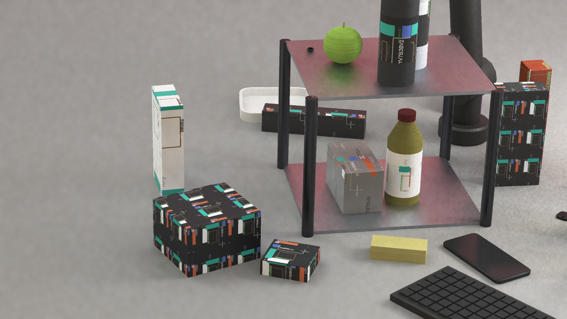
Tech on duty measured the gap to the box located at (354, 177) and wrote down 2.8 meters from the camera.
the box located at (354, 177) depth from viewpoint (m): 2.8
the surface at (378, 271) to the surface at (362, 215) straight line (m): 0.2
